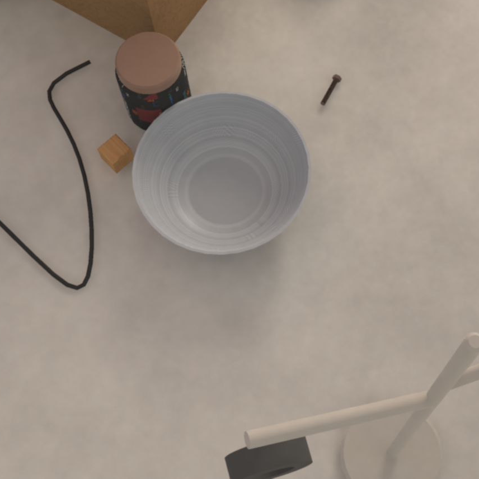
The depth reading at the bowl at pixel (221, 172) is 105 cm.
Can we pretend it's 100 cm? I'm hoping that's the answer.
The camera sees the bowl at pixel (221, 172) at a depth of 105 cm.
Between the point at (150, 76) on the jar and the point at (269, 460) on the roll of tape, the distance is 49 cm.
